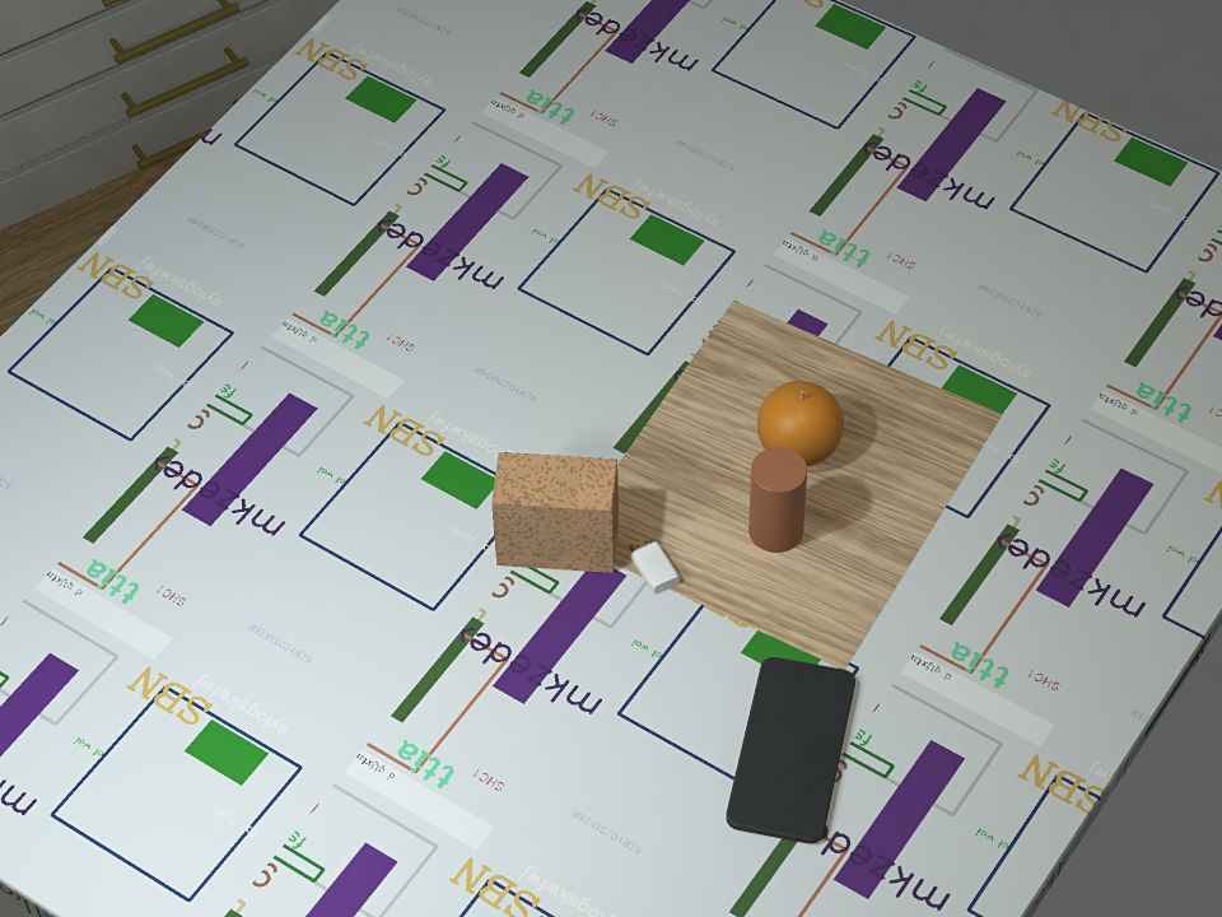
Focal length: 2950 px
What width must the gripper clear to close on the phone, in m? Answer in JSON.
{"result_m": 0.07}

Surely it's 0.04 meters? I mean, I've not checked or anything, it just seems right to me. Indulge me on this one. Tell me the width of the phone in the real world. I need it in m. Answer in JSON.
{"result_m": 0.07}

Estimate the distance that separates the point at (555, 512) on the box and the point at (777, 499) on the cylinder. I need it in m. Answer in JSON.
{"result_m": 0.18}

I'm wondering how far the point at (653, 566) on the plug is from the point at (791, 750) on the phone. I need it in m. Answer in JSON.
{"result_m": 0.2}

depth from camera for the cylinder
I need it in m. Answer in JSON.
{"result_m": 2.34}

